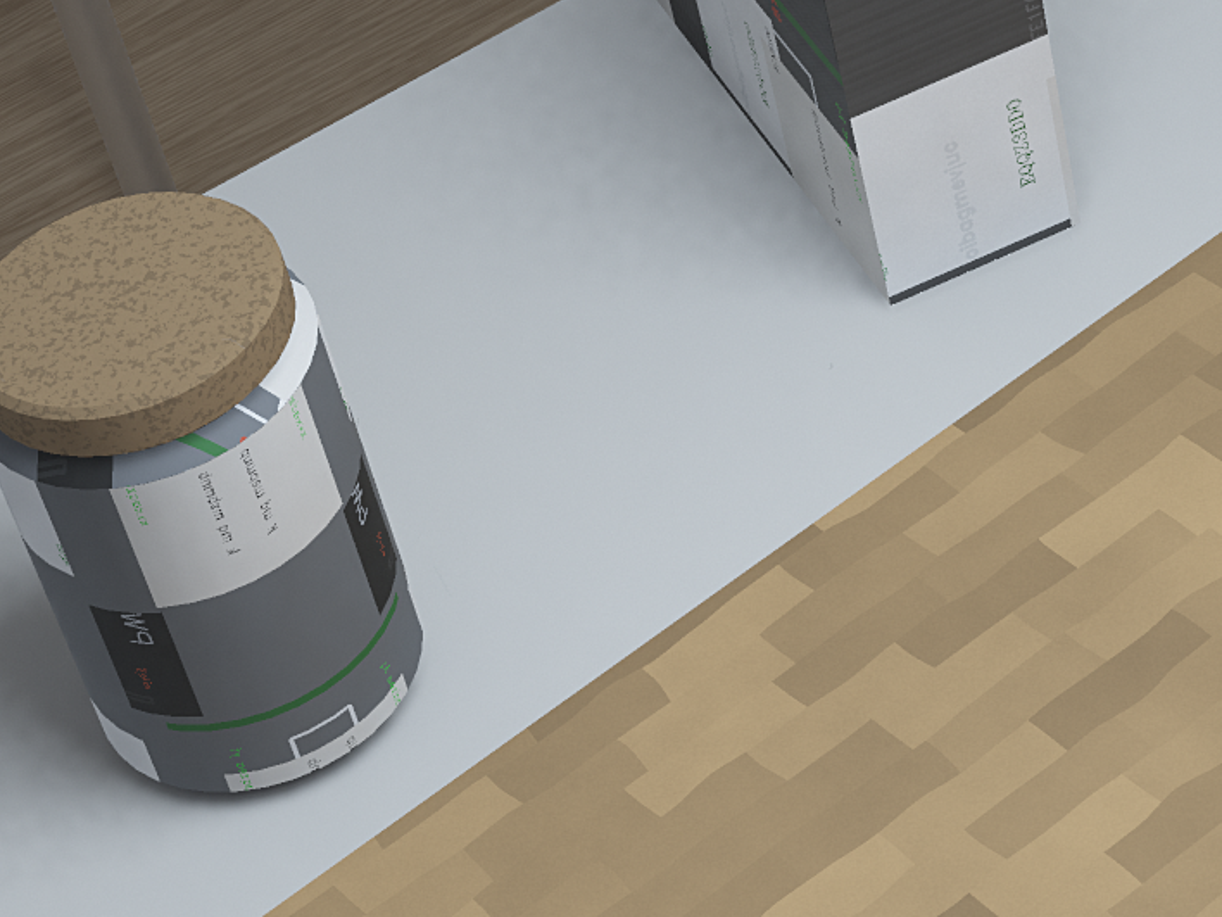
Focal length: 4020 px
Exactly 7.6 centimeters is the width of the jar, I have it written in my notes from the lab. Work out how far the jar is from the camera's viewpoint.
It's 84.3 centimeters away.

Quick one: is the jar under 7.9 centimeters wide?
yes

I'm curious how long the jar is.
13.5 centimeters end to end.

